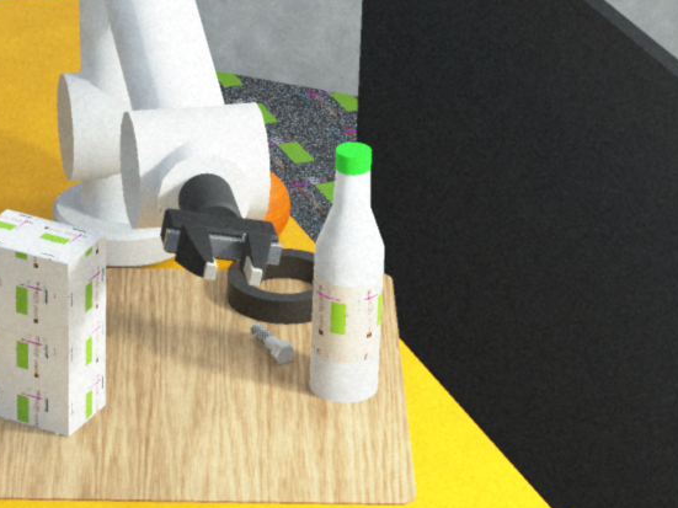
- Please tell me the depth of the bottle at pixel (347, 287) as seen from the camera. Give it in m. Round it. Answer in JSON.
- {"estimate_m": 2.8}
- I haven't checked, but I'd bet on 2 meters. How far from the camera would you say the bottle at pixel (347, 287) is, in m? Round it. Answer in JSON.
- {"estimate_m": 2.8}
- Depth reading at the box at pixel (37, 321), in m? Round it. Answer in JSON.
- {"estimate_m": 2.8}
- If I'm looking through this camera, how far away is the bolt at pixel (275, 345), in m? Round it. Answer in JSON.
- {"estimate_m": 2.9}
